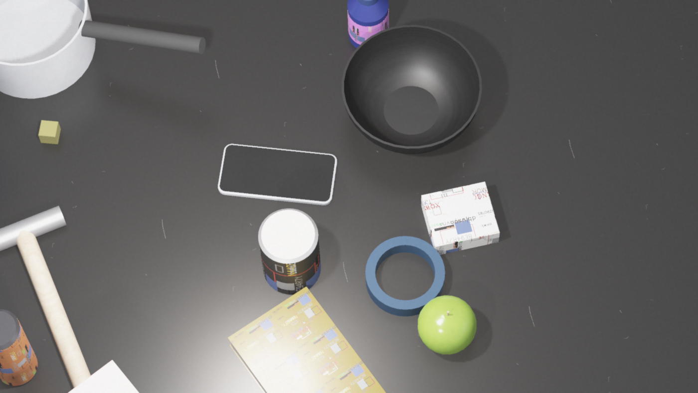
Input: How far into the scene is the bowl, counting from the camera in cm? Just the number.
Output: 253
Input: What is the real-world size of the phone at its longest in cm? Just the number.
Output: 15
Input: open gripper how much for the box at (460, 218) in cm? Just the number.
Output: 9
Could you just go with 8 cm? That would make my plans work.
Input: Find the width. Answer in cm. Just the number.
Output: 9
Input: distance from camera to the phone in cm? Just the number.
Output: 248
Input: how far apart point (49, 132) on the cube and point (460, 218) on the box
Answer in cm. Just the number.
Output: 55
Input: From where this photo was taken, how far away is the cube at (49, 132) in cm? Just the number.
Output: 249
